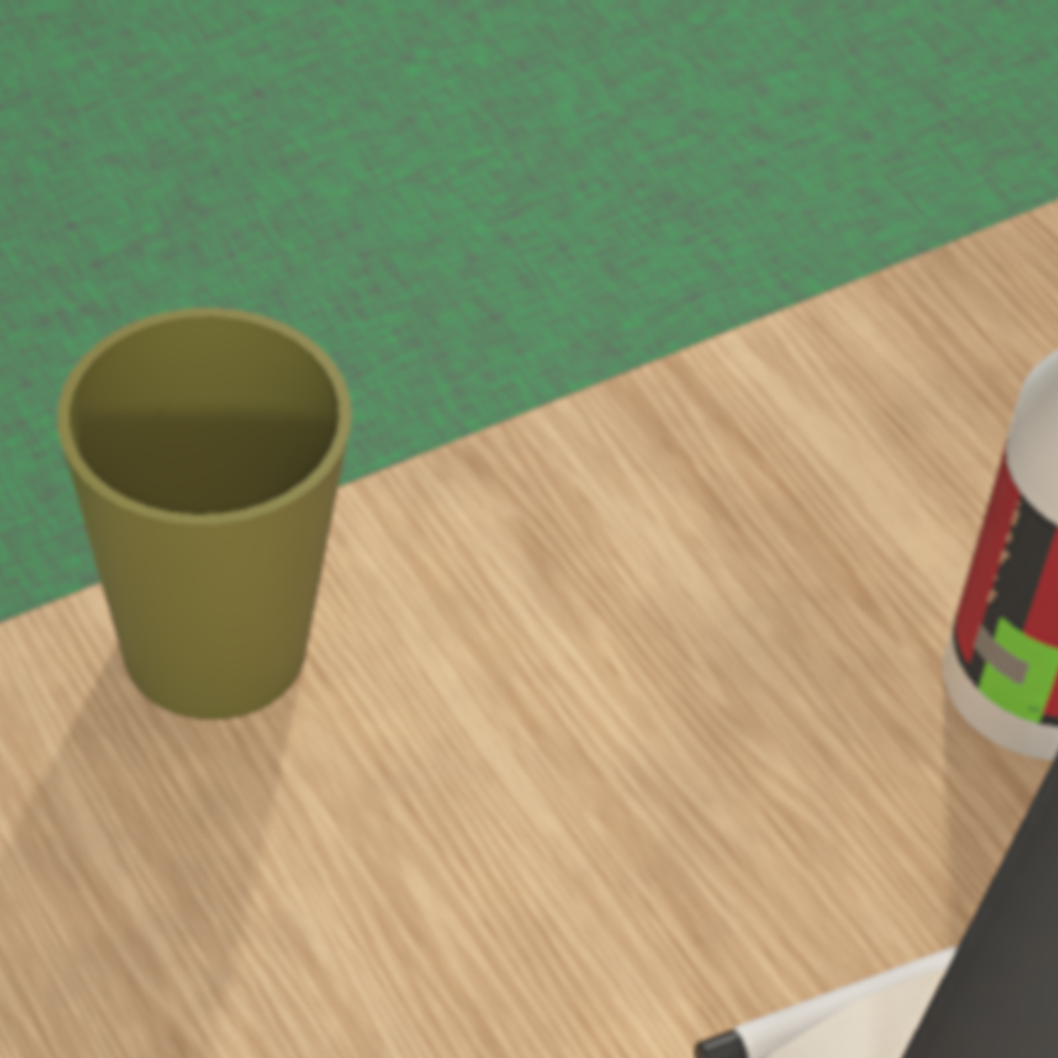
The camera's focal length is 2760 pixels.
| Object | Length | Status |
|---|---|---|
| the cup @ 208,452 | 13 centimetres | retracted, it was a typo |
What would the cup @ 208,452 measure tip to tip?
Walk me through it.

Distance ≈ 75.4 cm
Edges: (175, 312), (282, 694)
Size in the image = √((282 - 175)² + (694 - 312)²) = 397 px
True size = distance · size in the image / focal length = 75.4 · 397 / 2760 = 10.8 cm
